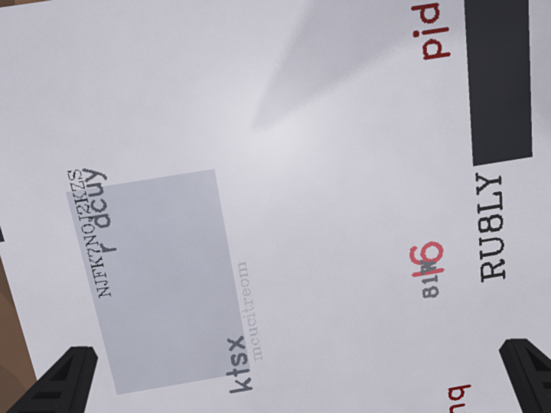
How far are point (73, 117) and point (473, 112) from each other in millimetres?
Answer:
130
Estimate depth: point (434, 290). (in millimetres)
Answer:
174
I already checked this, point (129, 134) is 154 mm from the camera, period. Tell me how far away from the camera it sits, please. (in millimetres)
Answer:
154
